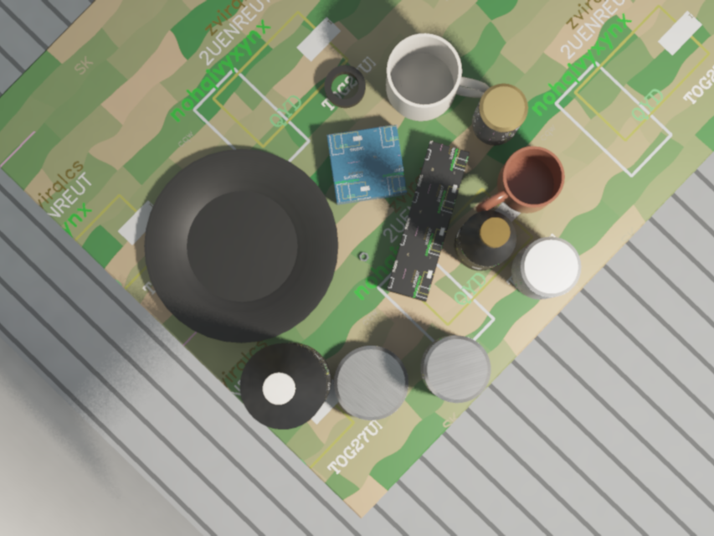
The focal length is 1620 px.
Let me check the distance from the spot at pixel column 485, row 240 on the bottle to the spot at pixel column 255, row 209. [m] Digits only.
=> 0.34
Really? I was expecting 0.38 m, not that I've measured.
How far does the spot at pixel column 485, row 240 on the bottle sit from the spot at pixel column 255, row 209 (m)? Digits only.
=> 0.34
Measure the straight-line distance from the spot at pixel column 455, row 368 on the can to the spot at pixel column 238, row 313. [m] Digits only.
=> 0.27
